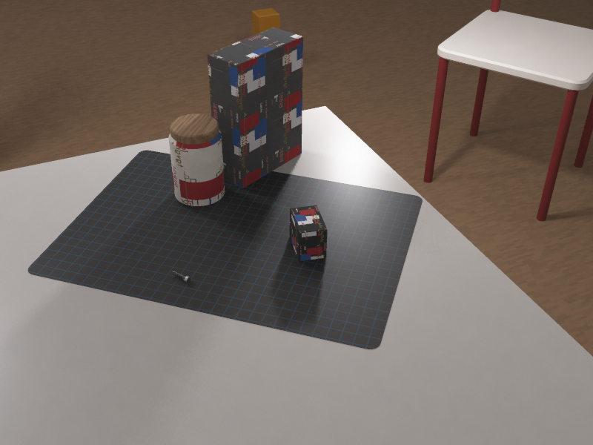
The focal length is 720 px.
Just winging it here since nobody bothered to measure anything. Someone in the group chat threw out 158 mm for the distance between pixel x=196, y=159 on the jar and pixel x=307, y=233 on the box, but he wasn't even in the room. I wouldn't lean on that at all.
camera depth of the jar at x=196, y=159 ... 1078 mm.
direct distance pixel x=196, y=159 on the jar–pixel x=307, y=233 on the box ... 212 mm.
